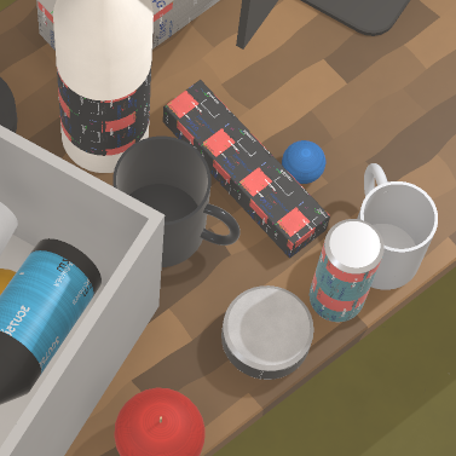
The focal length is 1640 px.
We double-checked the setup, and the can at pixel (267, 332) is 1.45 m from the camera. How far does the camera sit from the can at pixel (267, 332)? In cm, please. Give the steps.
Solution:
Depth: about 145.0 cm, as given
No estimate is needed, so the answer is 145.0 cm.
